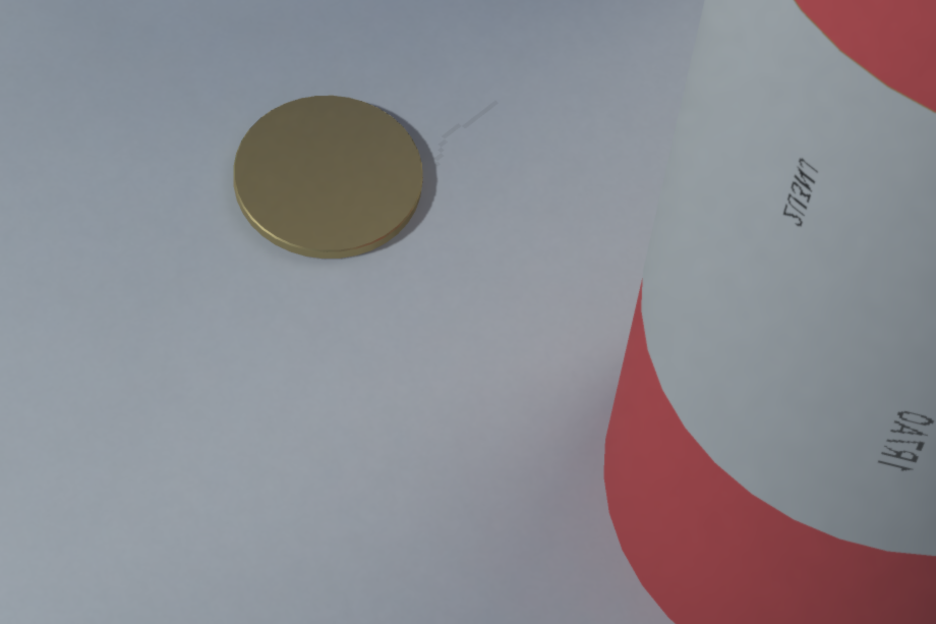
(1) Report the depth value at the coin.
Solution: 36.3 cm.
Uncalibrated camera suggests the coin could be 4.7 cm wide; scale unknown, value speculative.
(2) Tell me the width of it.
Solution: 2.5 cm.
